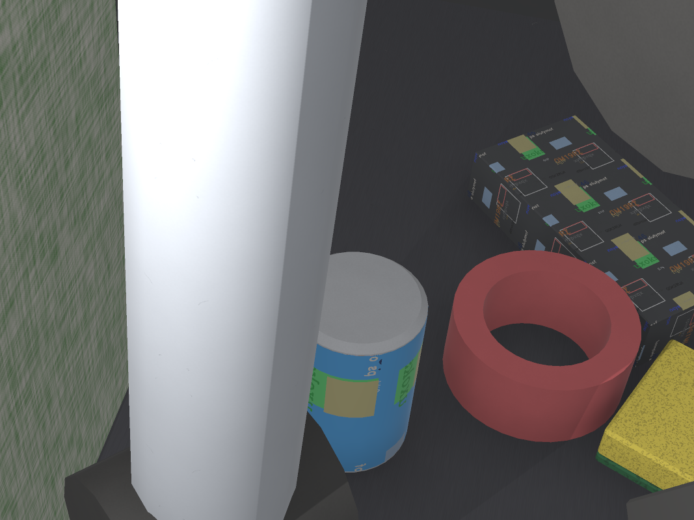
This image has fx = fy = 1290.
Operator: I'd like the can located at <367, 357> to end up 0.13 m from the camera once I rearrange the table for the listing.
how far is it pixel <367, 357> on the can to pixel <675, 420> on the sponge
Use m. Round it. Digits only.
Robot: 0.2
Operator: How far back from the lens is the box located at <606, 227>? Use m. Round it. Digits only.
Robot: 0.83
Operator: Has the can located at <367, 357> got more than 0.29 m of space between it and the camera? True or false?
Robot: true
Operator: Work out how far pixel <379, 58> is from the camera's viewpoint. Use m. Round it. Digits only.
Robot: 1.01
